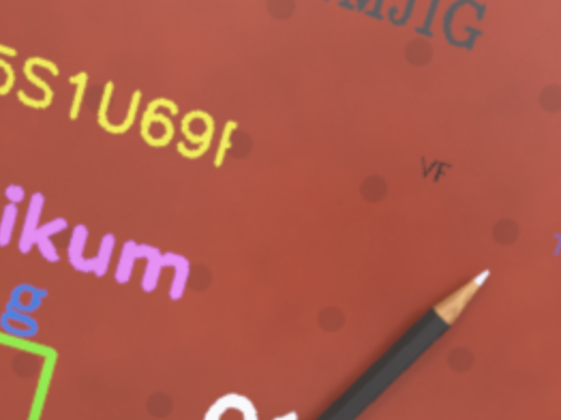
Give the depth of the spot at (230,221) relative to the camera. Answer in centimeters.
Approx. 25.3 cm.

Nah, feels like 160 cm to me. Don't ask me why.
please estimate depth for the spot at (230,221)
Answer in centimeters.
Approx. 25.3 cm.

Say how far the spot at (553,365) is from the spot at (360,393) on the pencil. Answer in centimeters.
Approx. 7 cm.

